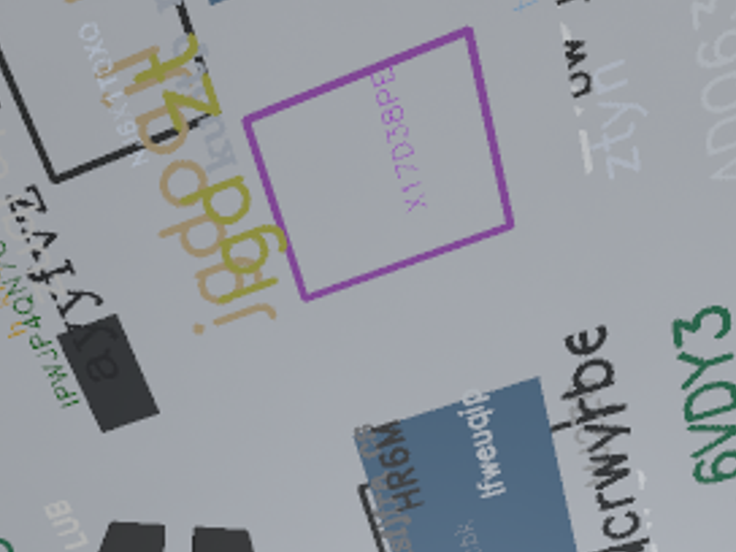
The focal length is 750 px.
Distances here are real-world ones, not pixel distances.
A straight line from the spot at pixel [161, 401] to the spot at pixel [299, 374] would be 0.03 metres long.
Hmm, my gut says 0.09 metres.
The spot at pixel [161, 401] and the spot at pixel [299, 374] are 0.03 metres apart.
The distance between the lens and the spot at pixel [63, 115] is 0.14 metres.
